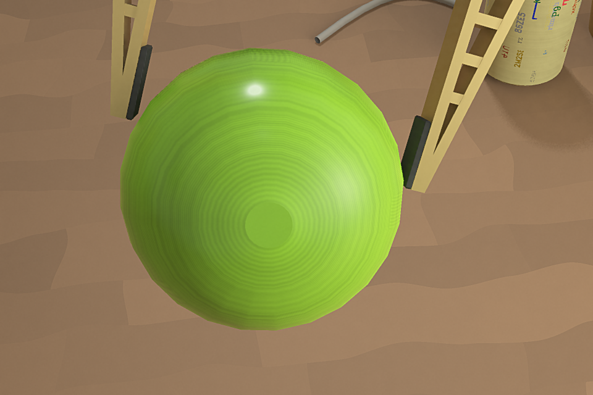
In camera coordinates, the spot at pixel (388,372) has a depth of 421 mm.
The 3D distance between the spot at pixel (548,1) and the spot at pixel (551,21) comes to 19 mm.
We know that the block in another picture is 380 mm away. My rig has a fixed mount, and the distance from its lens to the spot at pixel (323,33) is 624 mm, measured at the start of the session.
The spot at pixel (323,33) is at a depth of 624 mm.
